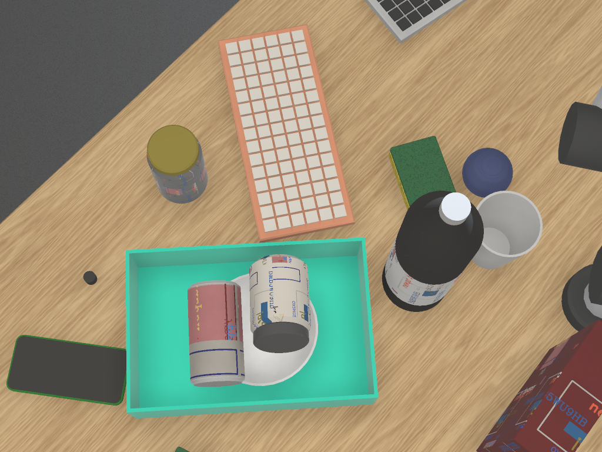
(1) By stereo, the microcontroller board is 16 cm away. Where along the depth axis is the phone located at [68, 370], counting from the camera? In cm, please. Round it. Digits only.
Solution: 119
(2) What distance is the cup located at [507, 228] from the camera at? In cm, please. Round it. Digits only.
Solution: 124
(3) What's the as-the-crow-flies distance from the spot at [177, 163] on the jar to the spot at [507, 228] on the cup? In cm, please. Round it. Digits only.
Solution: 44
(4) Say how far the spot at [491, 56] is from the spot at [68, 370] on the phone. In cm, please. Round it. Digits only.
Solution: 72
